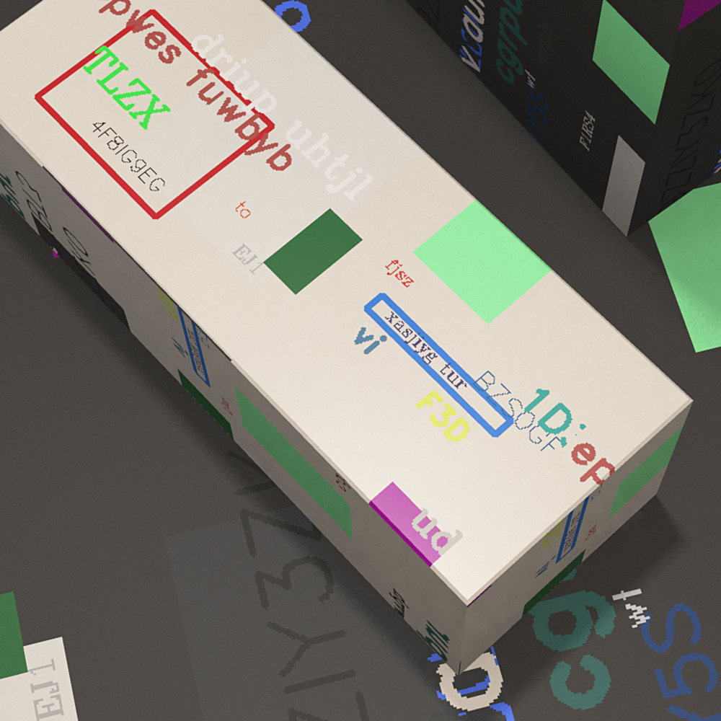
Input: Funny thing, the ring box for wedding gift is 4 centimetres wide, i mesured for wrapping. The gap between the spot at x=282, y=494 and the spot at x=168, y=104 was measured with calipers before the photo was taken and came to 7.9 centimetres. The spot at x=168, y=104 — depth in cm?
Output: The z-distance from the camera to the spot at x=168, y=104 is 32.9 centimetres.
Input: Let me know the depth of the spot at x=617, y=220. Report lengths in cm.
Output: The spot at x=617, y=220 is at a depth of 36.9 centimetres.
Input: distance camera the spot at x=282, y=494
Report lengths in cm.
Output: Along the camera's viewing axis, the spot at x=282, y=494 is 34.9 centimetres out.
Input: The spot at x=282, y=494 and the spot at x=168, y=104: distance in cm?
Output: The 3D distance between the spot at x=282, y=494 and the spot at x=168, y=104 comes to 7.9 centimetres.
